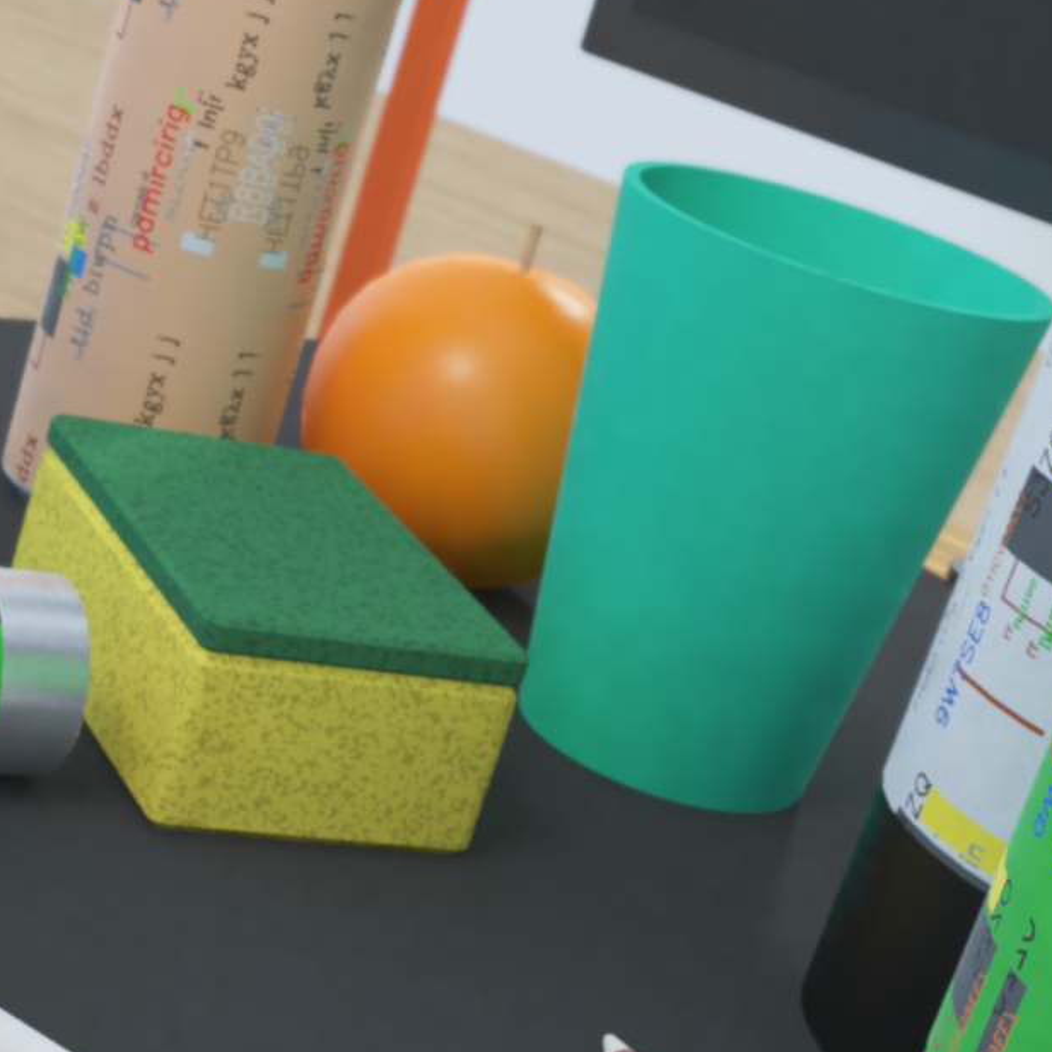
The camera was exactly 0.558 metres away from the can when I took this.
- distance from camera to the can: 0.558 metres
